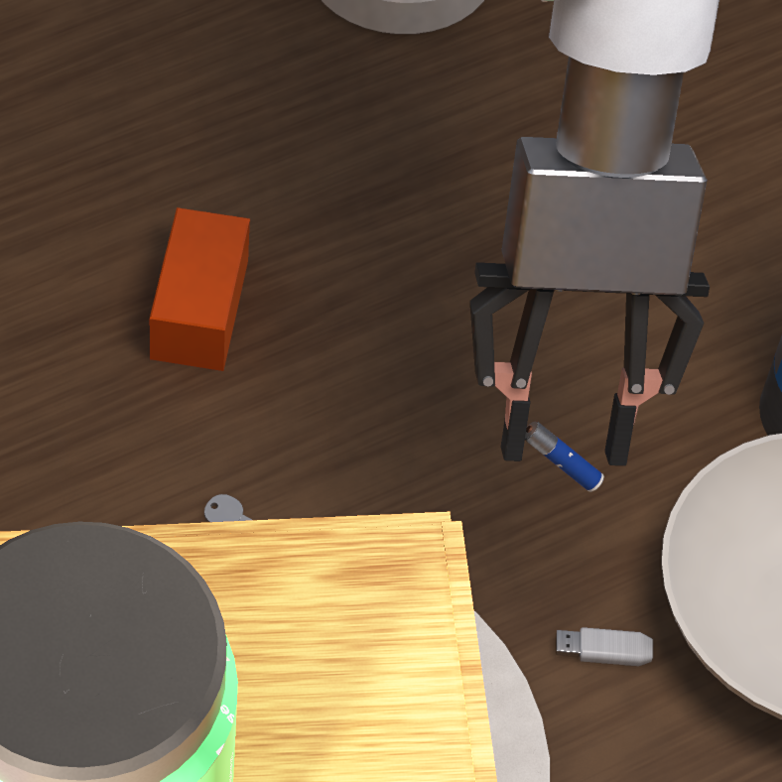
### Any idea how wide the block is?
Approx. 4.5cm.

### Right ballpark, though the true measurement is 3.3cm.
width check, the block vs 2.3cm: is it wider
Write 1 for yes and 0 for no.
1

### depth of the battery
Approx. 87cm.

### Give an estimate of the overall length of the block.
Approx. 6.3cm.

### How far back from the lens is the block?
Approx. 100.8cm.

